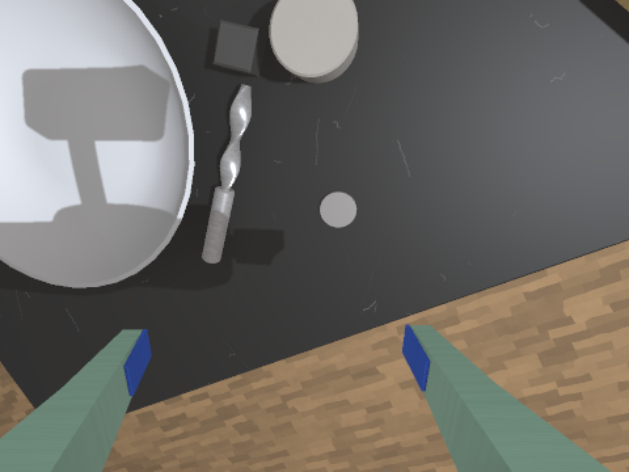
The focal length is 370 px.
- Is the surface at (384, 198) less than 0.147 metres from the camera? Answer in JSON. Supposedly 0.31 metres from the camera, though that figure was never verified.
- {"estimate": false}
